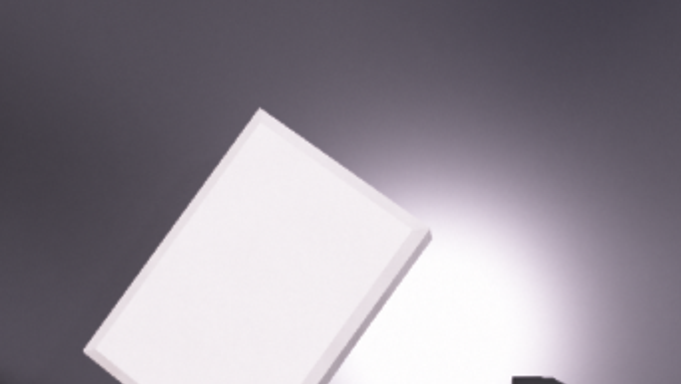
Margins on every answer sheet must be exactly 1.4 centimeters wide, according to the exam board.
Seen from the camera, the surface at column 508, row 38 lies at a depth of 14.8 centimeters.
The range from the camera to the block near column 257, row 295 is 13 centimeters.
